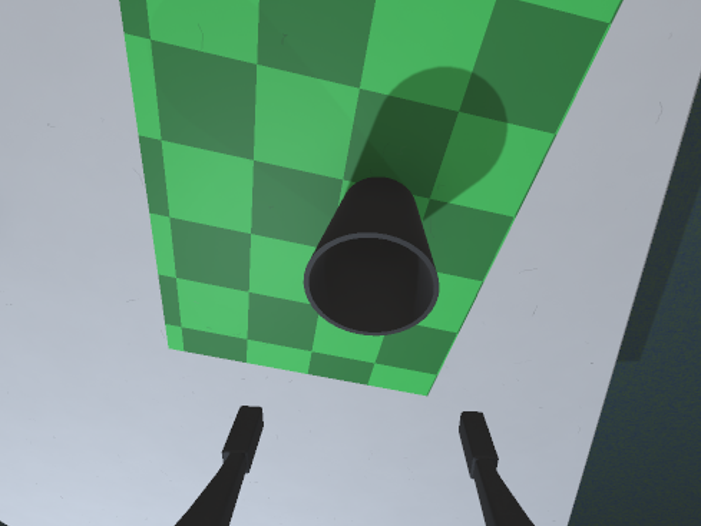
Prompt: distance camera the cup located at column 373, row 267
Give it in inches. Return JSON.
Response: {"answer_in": 12}

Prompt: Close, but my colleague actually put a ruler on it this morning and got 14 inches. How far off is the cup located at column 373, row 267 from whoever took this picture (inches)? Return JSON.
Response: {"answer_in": 14}

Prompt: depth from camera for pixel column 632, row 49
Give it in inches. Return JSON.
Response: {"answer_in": 10.8}

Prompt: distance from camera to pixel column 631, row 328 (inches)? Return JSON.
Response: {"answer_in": 59.1}

